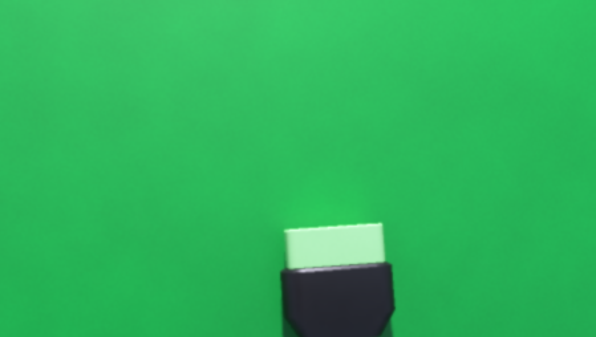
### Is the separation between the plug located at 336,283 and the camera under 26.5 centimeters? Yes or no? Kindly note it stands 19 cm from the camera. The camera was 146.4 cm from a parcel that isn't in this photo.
yes

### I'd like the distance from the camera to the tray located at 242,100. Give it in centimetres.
around 20.2 centimeters

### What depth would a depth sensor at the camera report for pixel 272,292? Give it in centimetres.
around 19.9 centimeters

